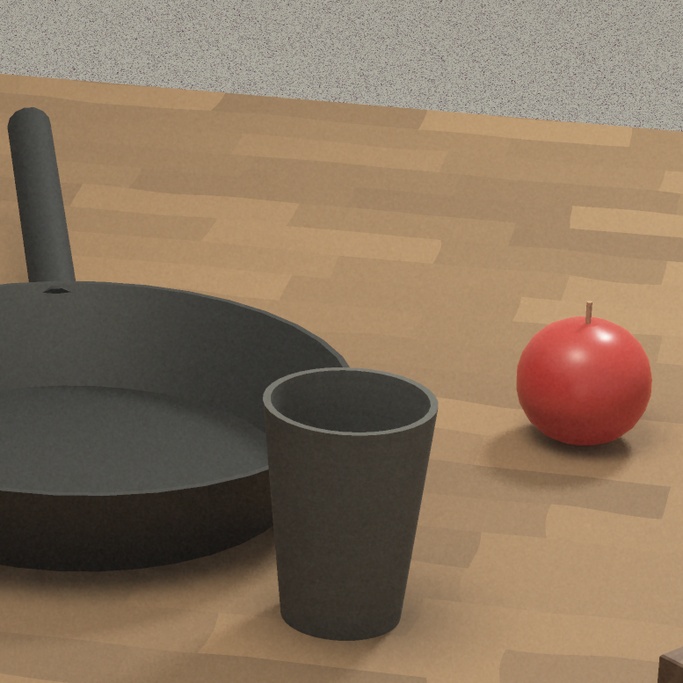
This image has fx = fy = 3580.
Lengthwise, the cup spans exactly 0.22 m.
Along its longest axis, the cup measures 0.22 m.
